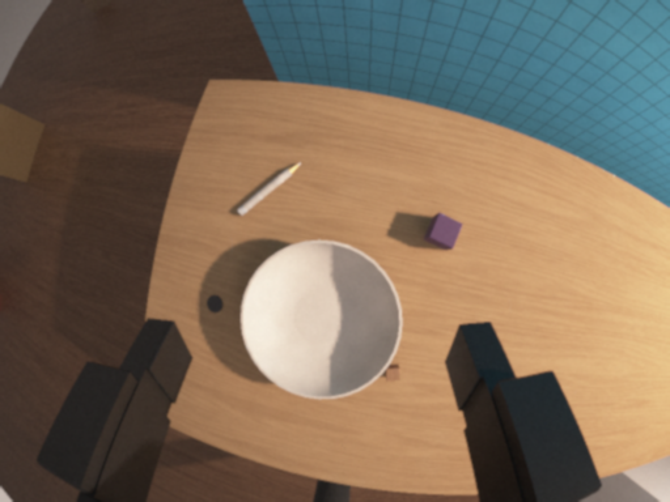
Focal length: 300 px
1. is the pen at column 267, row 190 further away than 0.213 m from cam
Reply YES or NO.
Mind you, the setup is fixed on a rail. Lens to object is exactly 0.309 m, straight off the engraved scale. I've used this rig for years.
YES
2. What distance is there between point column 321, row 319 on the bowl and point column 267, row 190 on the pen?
0.148 m
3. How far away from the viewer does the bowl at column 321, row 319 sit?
0.301 m
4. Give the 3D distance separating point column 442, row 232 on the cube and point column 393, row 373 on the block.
0.149 m
